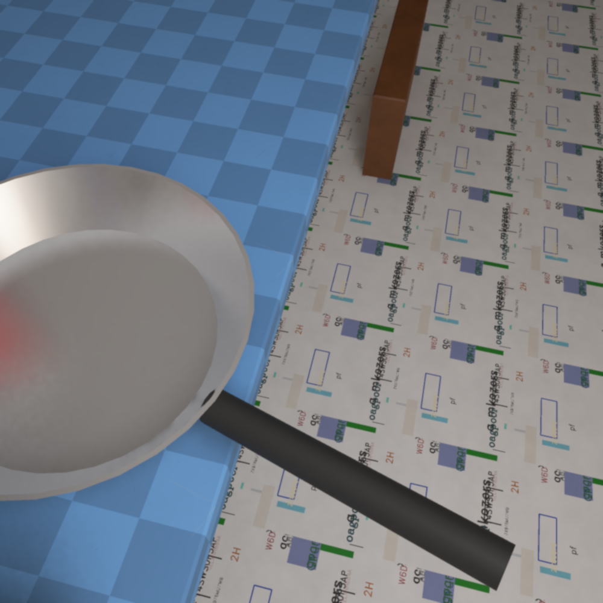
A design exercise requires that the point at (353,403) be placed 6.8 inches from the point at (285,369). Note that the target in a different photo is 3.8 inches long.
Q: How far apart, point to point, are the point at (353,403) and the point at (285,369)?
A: 6.6 inches
